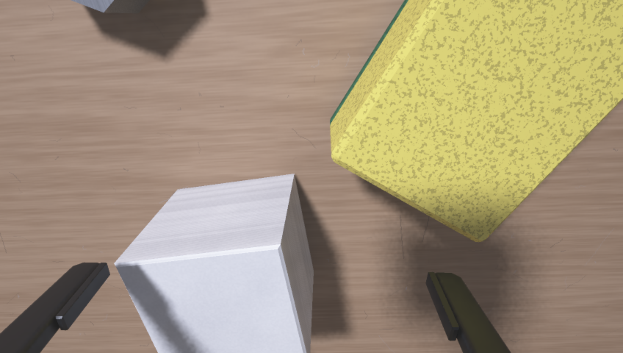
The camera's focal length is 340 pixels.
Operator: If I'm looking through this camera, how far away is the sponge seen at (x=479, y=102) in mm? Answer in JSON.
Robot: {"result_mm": 88}
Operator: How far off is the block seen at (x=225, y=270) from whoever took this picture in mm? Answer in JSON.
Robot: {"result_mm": 99}
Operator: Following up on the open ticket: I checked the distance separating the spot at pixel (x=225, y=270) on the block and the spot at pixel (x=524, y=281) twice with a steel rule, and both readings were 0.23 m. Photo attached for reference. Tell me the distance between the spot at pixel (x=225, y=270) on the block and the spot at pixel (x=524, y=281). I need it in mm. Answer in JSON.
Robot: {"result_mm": 230}
